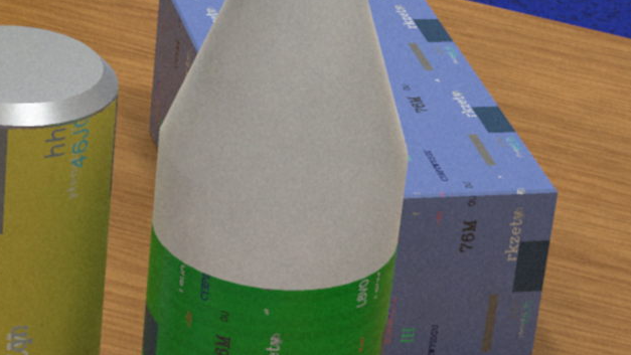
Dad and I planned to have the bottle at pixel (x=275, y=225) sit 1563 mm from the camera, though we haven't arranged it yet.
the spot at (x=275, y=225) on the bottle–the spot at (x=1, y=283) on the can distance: 91 mm.
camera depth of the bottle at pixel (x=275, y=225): 606 mm.
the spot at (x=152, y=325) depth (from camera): 640 mm.
